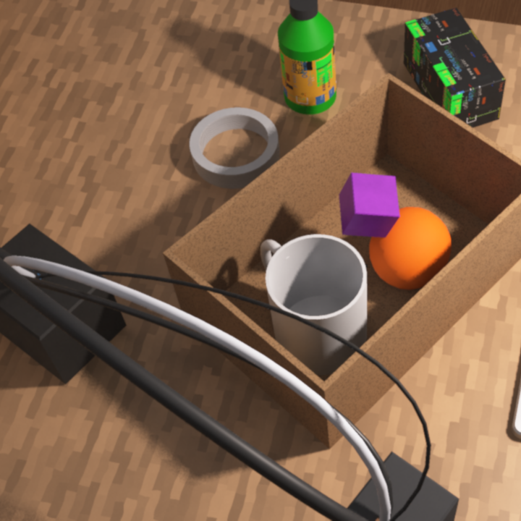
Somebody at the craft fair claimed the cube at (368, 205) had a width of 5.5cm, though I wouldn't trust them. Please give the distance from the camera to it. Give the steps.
Actual size ~ 5.6 cm
Opposite edges: (339, 205), (398, 205)
Apparent size = 398 - 339 = 59 px
Focal length ~ 960 px
Distance from the camera = focal length * actual size / apparent size = 960 * 5.6 / 59 = 91.1 cm
